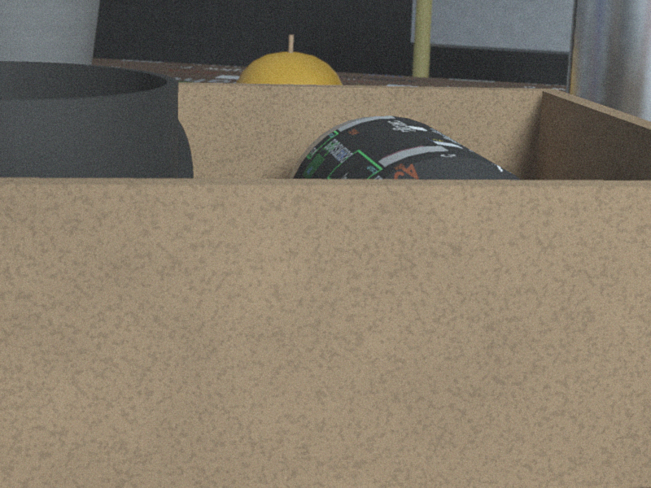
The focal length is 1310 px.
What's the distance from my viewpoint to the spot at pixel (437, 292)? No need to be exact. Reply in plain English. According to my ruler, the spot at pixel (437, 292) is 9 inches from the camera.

It's 9 inches.

